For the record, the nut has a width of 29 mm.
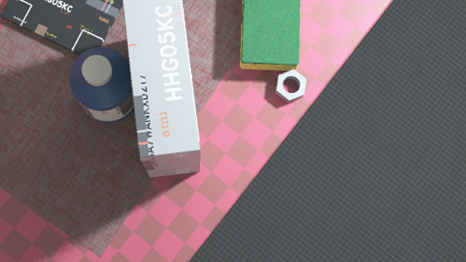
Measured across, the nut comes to 29 mm.
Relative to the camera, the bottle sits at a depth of 847 mm.
